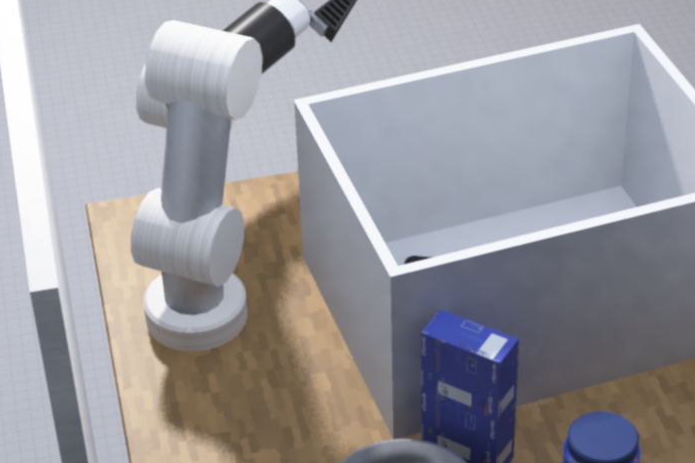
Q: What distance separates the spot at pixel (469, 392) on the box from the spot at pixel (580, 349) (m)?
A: 0.17m
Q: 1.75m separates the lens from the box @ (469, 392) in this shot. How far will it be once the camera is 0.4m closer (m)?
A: 1.35m
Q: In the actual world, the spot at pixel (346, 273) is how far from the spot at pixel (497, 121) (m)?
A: 0.28m
